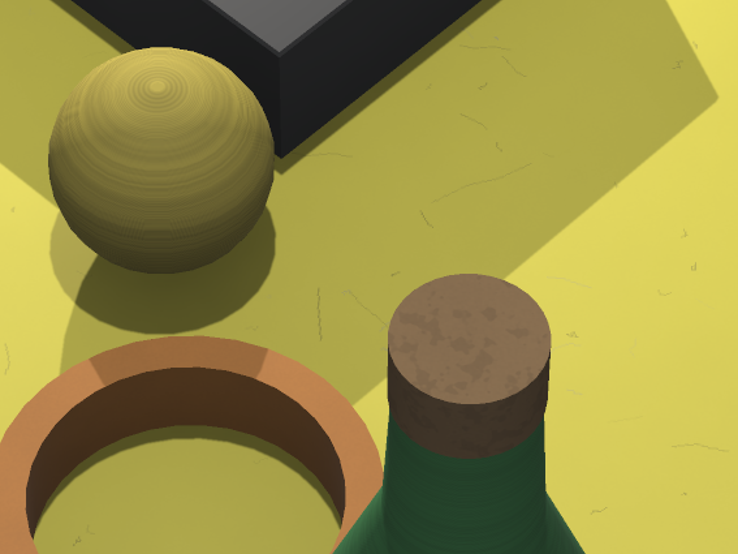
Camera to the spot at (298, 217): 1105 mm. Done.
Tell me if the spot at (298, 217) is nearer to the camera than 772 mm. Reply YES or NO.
NO
